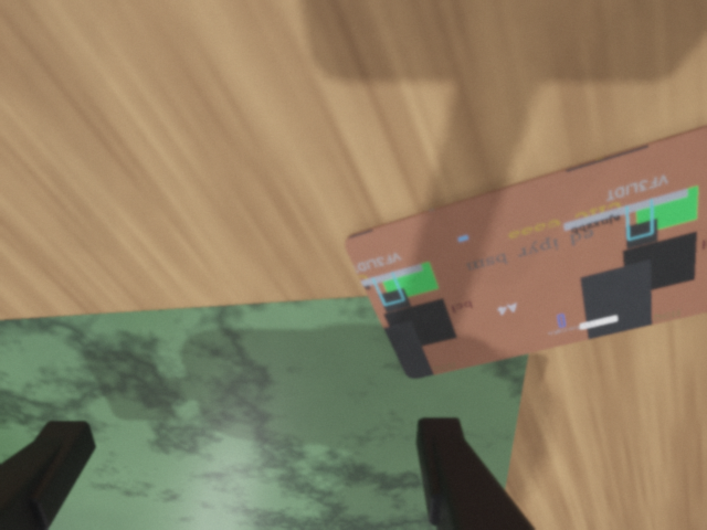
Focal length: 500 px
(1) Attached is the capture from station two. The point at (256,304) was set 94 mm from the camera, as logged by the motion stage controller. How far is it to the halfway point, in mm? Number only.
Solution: 47
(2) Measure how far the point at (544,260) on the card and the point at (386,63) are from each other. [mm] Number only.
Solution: 43
